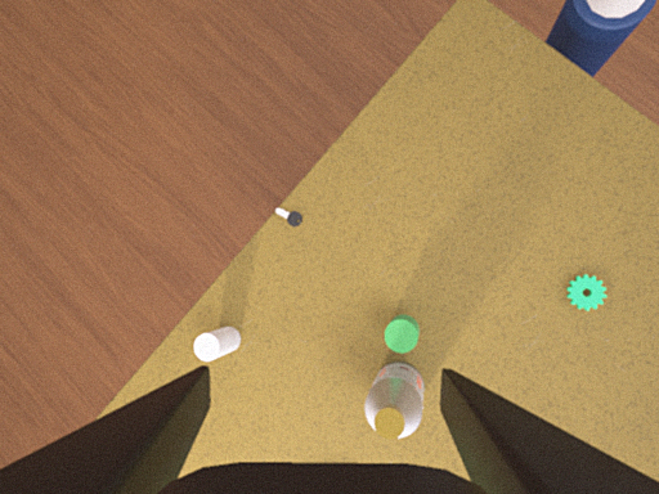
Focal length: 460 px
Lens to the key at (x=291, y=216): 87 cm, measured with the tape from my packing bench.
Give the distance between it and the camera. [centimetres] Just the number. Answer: 87
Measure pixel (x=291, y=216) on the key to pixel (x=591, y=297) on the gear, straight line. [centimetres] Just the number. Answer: 52.9
